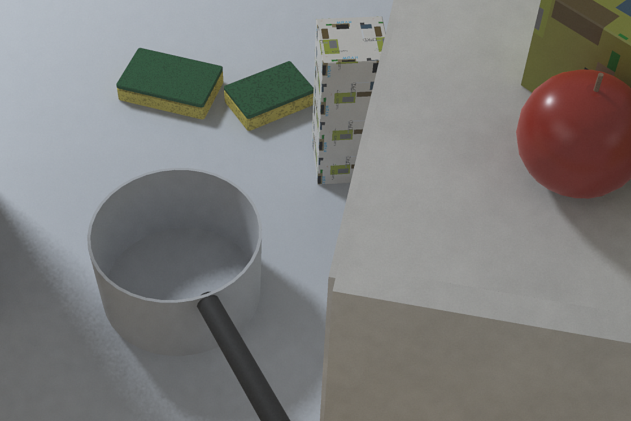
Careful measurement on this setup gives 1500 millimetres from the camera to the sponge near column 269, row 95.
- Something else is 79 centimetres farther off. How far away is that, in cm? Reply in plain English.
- It works out to 229 centimetres.
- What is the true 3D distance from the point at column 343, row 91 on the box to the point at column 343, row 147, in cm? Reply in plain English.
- I get 9.8 centimetres.
